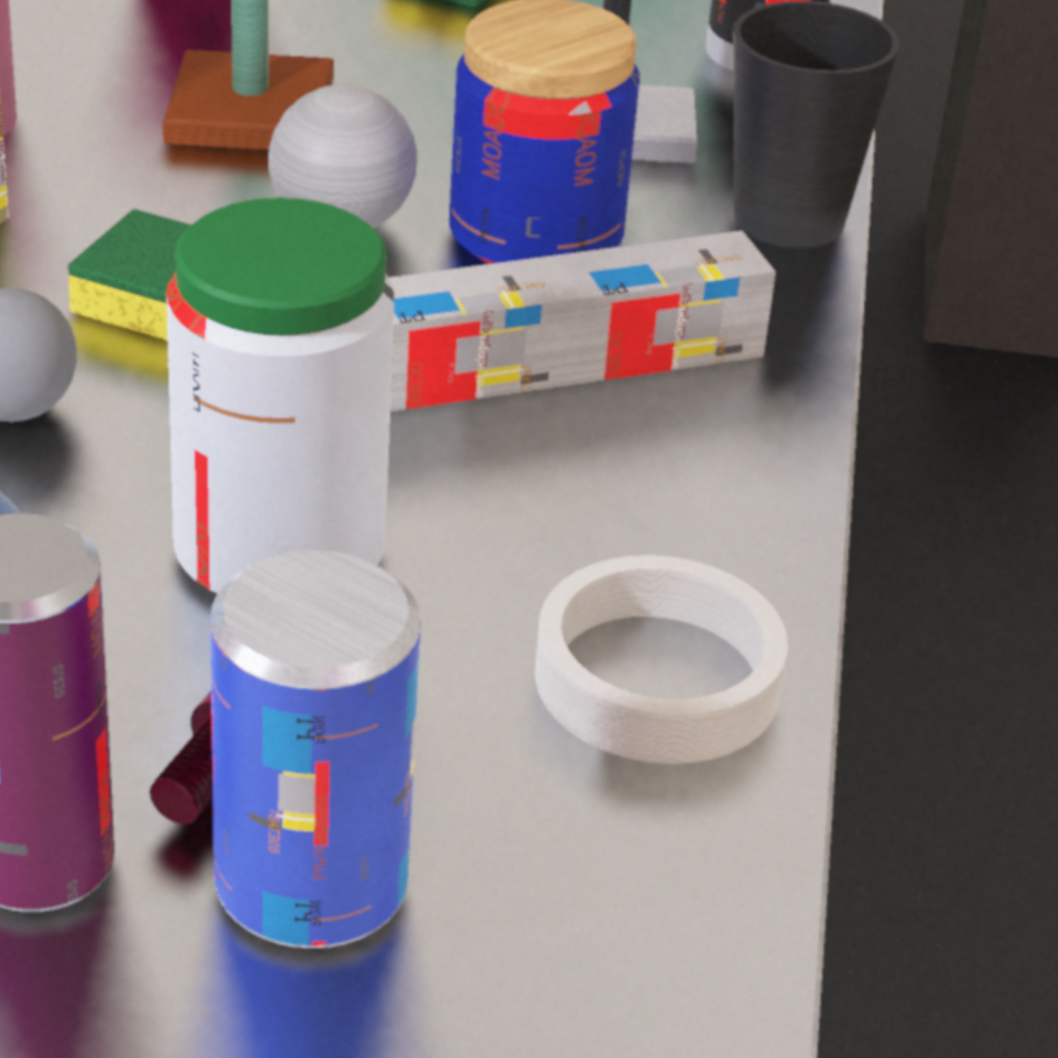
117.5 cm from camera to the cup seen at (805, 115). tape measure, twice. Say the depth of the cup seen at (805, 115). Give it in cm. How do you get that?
Depth = 117.5 cm (your figure)
Answer: 117.5 cm
